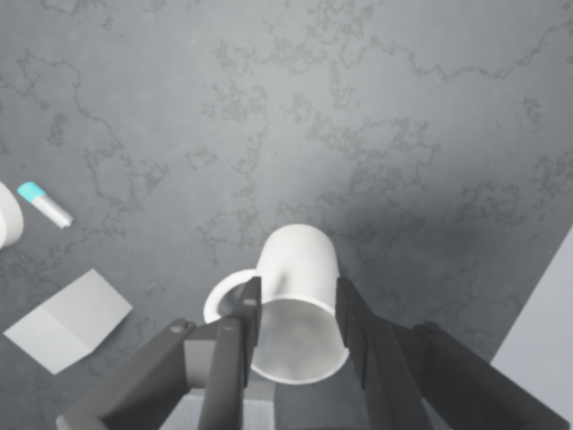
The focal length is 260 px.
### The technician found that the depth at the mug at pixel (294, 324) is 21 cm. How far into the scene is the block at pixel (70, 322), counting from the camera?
Approx. 23 cm

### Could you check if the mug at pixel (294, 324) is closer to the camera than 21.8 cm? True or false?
True

